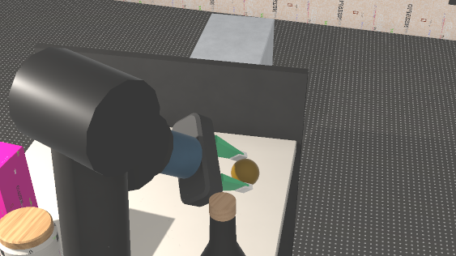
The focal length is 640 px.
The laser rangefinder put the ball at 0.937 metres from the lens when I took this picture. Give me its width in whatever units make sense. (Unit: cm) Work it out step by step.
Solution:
Distance = 93.7 cm (given)
Edge pixels: (232, 166), (258, 173)
Size in the image = sqrt((258 - 232)^2 + (173 - 166)^2) = 27 px
Physical size = distance * size in the image / focal length = 93.7 * 27 / 640 = 4.0 cm
